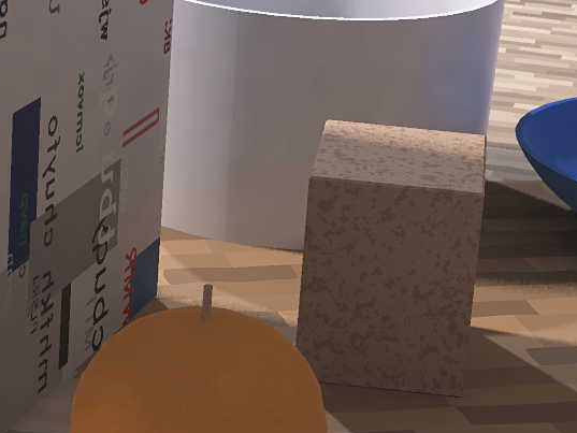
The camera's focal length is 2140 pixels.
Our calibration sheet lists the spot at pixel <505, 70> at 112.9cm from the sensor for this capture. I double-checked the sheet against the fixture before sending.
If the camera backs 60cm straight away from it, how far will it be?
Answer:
172.9cm
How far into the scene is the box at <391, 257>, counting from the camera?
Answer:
Approx. 70.8cm
